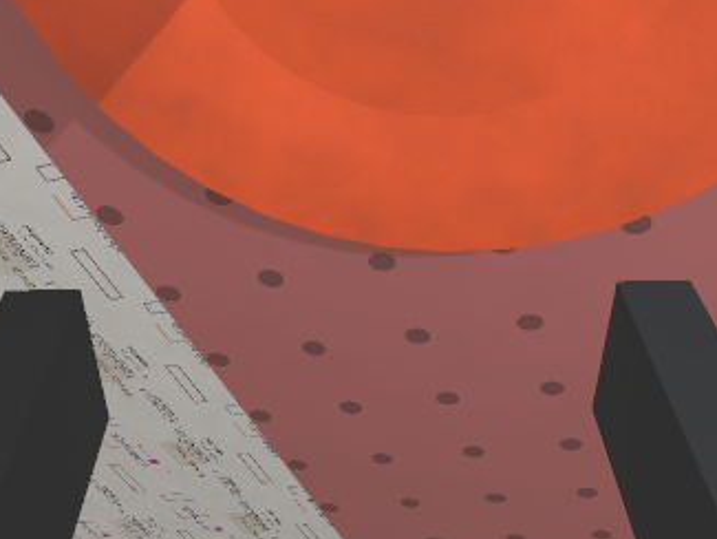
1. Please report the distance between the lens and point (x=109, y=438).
186.7 cm.
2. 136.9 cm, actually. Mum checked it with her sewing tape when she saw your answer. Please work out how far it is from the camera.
136.9 cm.
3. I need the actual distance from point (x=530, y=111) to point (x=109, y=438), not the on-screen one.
127.6 cm.
